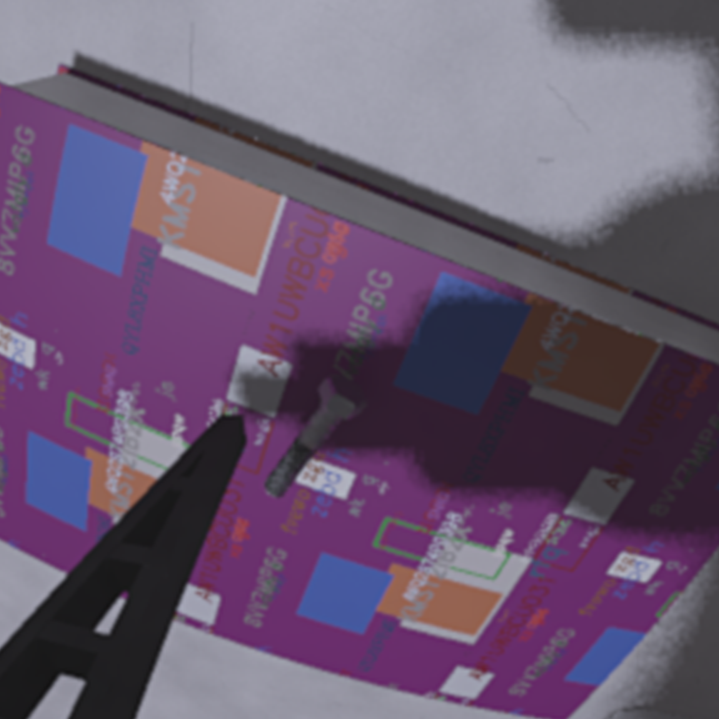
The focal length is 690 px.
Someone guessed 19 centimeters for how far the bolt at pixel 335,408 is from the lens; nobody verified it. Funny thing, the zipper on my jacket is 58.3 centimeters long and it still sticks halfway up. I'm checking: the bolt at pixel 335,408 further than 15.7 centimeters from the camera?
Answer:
No
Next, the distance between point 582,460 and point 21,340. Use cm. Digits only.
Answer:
12
